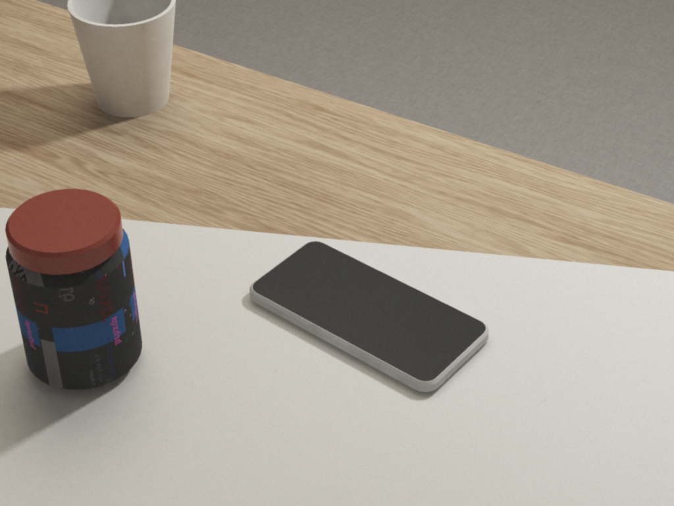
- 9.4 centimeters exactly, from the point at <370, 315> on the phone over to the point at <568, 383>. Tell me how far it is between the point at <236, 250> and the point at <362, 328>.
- 9 centimeters
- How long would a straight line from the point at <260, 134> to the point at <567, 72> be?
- It comes to 134 centimeters.
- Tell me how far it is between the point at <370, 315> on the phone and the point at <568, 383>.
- It's 9.4 centimeters.
